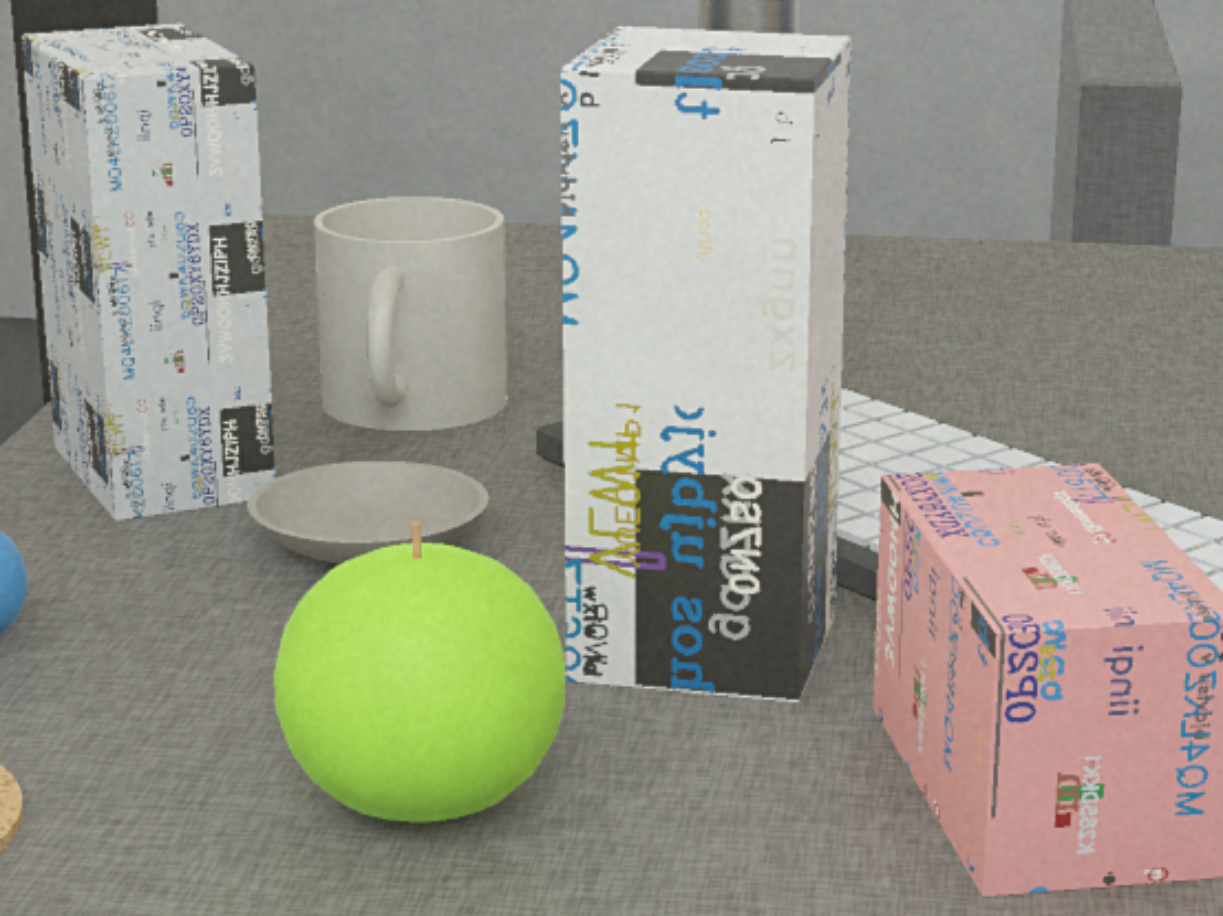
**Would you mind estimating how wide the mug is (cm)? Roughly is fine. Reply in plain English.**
About 8 centimetres across.

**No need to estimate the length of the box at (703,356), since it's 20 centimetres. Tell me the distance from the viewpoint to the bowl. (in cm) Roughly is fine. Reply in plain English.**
The camera is 95 centimetres from the bowl.

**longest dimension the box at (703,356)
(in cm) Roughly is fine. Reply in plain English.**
It's 20 centimetres long.

